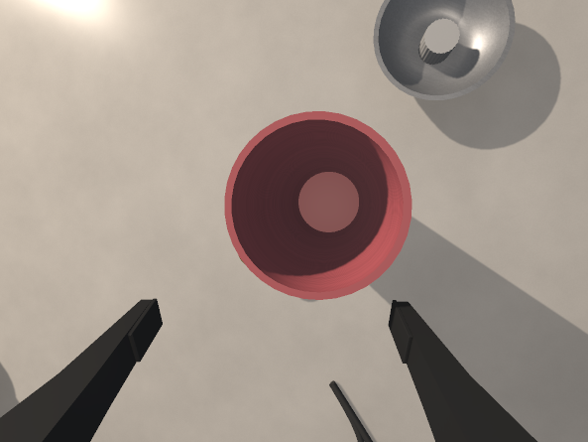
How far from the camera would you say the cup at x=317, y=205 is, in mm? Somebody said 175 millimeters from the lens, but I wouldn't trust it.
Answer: ~209 millimeters
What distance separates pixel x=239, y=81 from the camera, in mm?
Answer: ~216 millimeters
